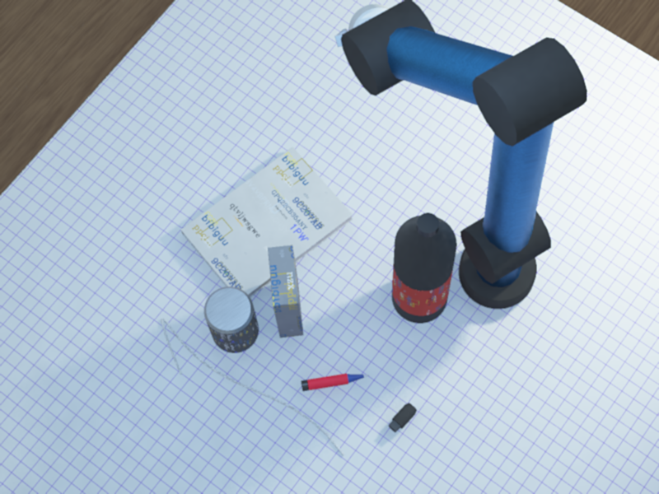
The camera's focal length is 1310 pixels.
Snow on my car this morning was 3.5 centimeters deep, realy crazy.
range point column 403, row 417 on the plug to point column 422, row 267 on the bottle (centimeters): 27
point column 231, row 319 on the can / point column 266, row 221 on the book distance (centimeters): 22
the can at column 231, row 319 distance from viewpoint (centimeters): 193
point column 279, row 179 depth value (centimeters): 211
